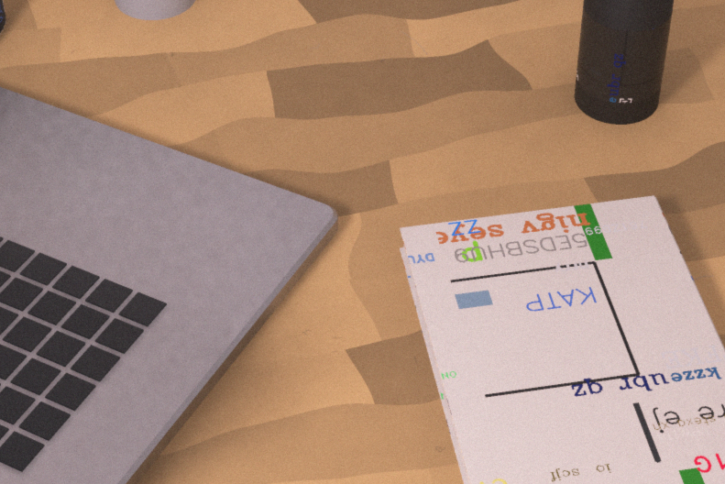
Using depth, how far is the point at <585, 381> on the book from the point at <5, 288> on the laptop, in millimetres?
274 millimetres.
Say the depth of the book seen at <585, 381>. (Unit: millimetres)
715 millimetres.
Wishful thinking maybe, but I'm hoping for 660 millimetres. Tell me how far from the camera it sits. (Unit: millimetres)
715 millimetres.
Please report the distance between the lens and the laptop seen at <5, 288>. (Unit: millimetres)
763 millimetres.
